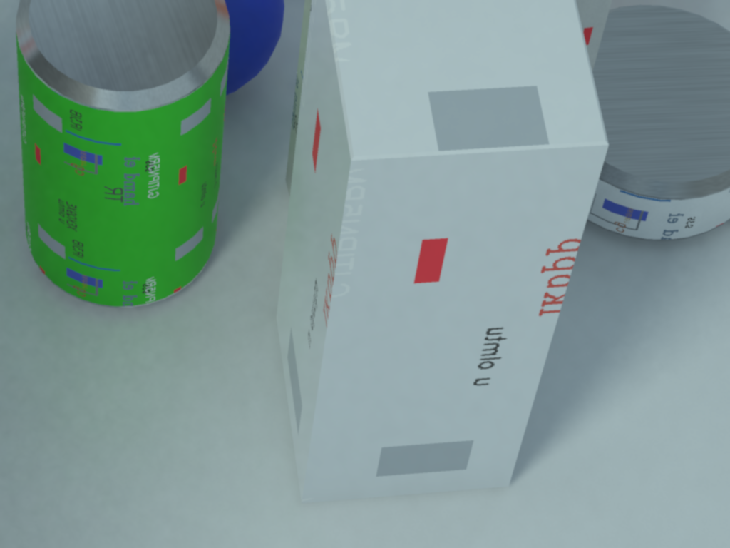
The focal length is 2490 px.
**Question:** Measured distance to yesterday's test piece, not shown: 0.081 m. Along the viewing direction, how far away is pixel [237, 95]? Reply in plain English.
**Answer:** 0.907 m.

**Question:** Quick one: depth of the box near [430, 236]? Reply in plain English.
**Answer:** It's 0.691 m away.

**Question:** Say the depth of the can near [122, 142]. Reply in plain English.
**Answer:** 0.768 m, roughly.

